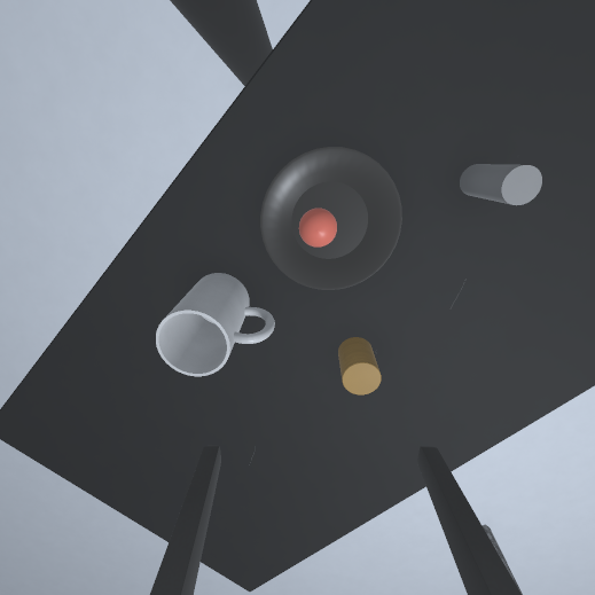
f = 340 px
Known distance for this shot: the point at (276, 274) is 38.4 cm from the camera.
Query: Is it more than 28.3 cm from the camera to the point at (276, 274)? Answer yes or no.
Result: yes
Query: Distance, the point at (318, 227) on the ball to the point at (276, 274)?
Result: 8.4 cm
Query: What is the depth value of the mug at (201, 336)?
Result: 37 cm
